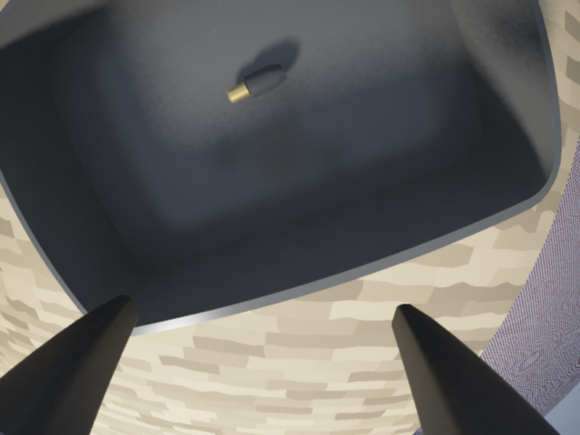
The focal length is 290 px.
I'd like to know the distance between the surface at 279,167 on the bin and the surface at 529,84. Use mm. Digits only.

168

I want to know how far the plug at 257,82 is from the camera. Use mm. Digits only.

156

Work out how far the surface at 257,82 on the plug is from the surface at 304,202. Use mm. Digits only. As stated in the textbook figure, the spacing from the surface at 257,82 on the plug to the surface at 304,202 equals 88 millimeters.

88

